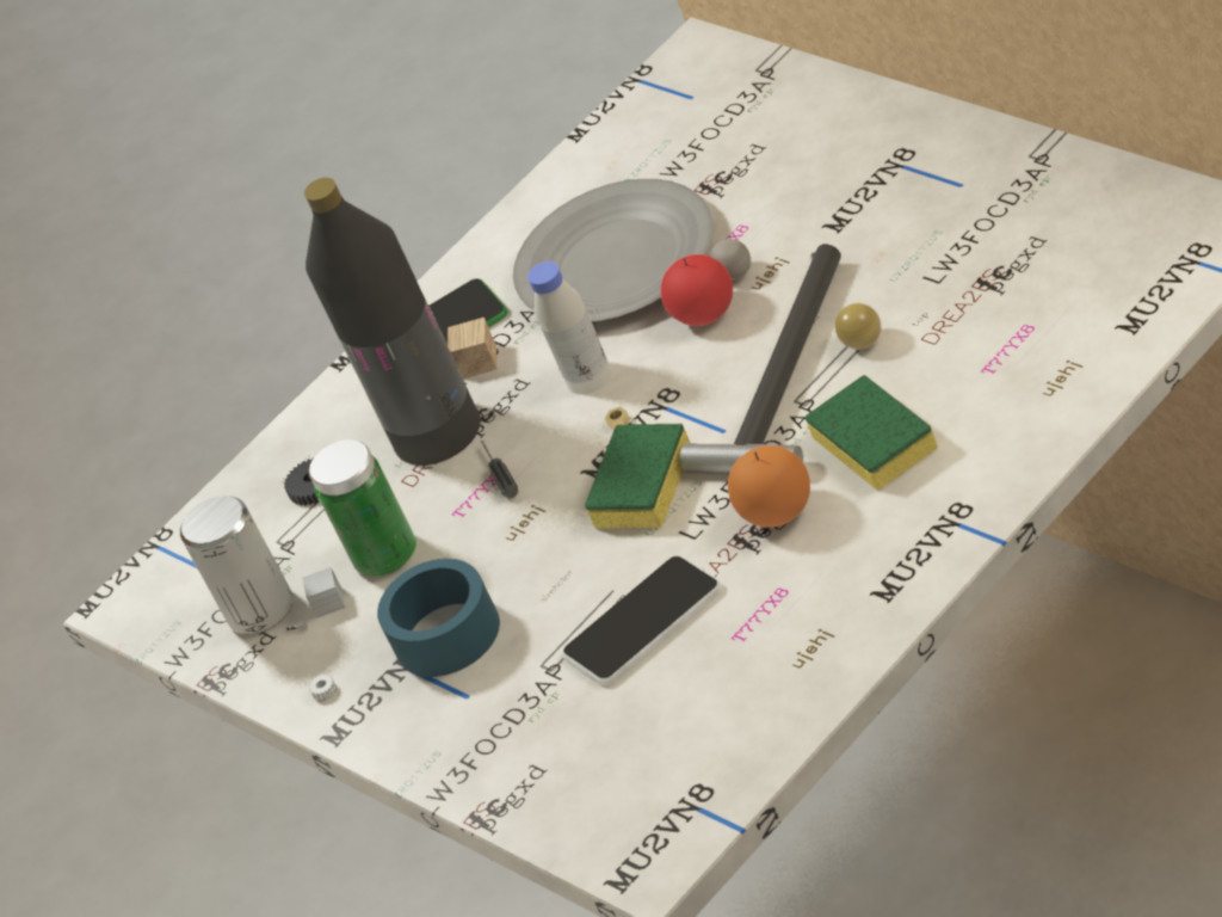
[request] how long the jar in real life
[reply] approximately 0.13 m
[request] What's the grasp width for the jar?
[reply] approximately 0.06 m
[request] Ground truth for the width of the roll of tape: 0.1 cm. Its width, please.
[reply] I think there's been a mix-up: it looks like 0.1 m, not 0.1 cm.
